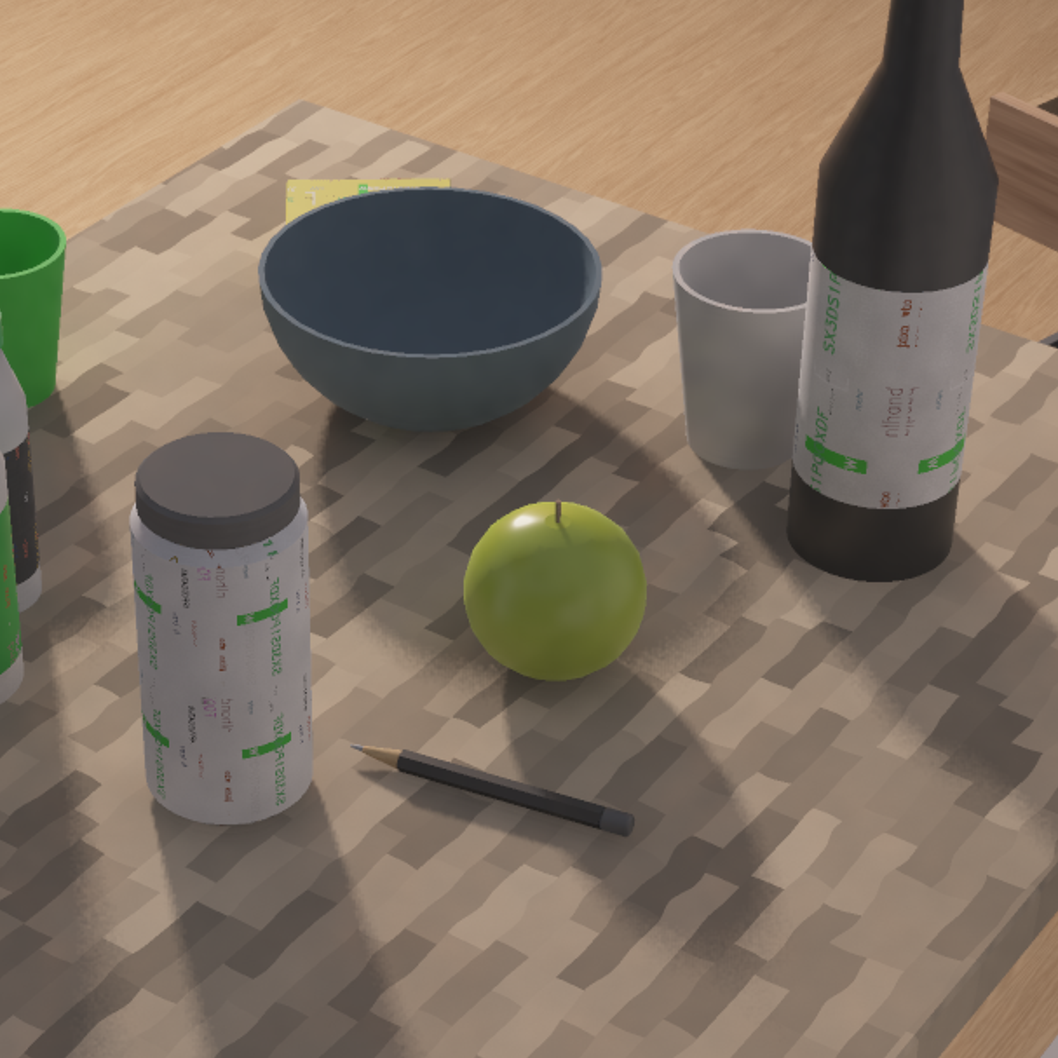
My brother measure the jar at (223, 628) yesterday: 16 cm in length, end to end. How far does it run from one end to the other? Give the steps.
Actual span ≈ 16.0 cm (given)
So the length is 16.0 cm.
